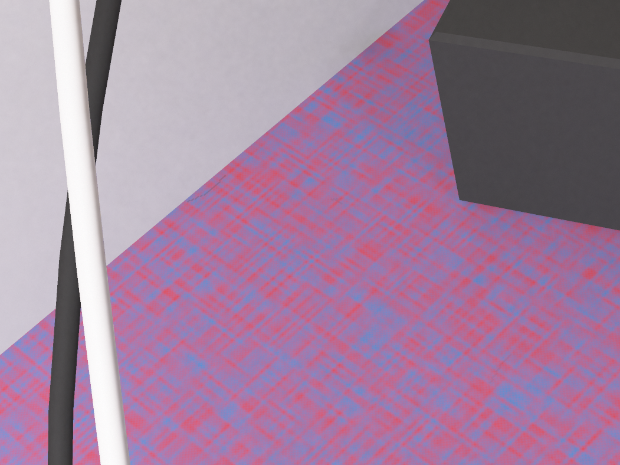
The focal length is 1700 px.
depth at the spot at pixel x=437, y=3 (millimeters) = 642
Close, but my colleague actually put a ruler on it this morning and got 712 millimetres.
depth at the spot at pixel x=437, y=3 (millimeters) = 712
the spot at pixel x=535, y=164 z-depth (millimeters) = 600
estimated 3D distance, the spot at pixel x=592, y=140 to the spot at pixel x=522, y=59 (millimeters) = 40
